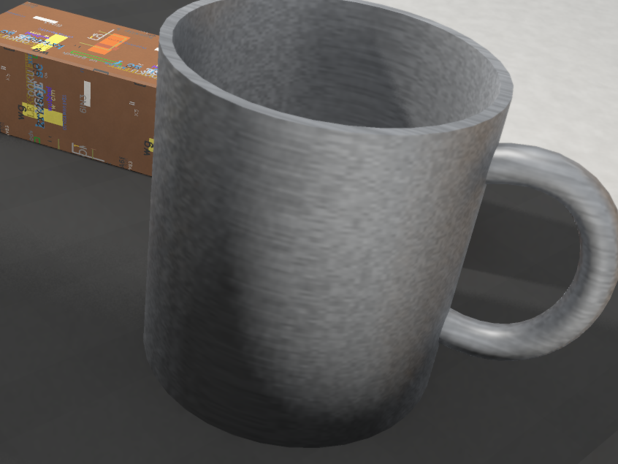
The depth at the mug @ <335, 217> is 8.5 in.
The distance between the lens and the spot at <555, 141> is 119.1 in.
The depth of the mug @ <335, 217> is 8.5 in.
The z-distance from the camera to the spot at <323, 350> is 9.5 in.
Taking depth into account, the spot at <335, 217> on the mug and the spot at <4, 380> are 4.9 in apart.
